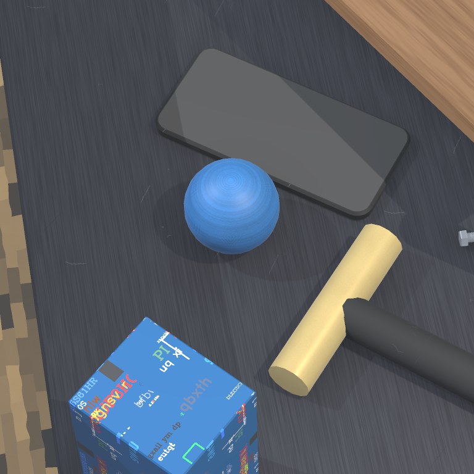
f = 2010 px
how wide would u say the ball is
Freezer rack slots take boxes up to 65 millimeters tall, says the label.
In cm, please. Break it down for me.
Distance from the camera ~ 117.5 cm
Edges: (184, 206), (279, 206)
Size in the image = 279 - 184 = 95 px
Real size = distance from the camera * size in the image / focal length = 117.5 * 95 / 2010 = 5.6 cm
